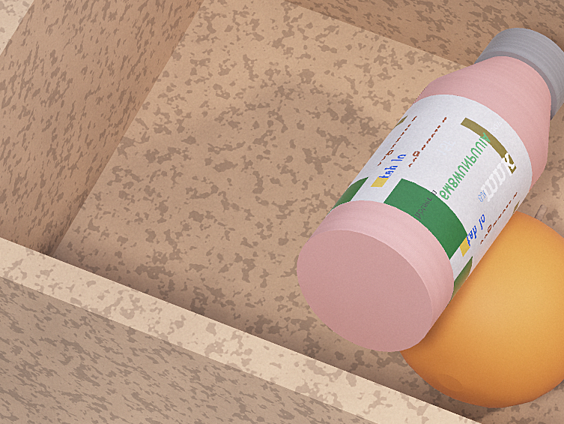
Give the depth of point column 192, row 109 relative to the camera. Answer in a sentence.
The distance between the lens and point column 192, row 109 is 151 cm.
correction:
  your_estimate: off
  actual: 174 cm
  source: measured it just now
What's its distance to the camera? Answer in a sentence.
The camera is separated from point column 192, row 109 by 174 cm.
